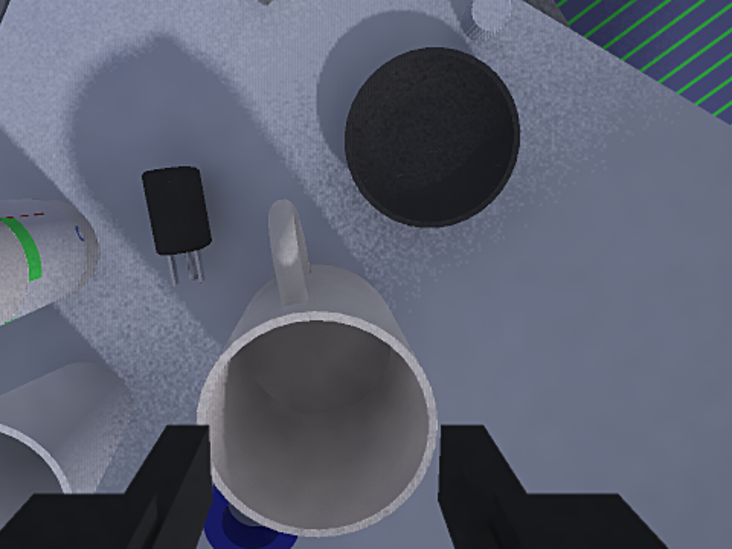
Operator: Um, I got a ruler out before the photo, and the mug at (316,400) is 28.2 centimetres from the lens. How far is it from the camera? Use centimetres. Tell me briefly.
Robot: No need to estimate: it's 28.2 centimetres.
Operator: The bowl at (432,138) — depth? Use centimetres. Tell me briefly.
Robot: 26.4 centimetres from the camera.
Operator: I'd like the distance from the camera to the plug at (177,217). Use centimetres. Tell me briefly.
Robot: 22.7 centimetres from the camera.
